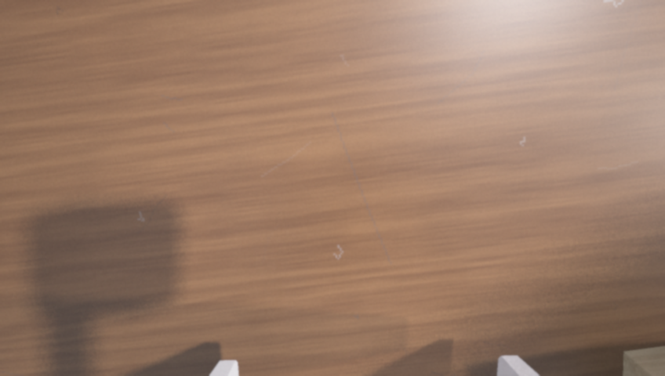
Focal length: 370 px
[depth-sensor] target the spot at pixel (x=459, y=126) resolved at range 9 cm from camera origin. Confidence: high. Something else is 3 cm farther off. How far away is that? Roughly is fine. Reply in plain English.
Going by the figure you gave, it's 12 cm.
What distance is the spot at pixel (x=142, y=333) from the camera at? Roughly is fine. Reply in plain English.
The distance from the camera to the spot at pixel (x=142, y=333) is 10 cm.
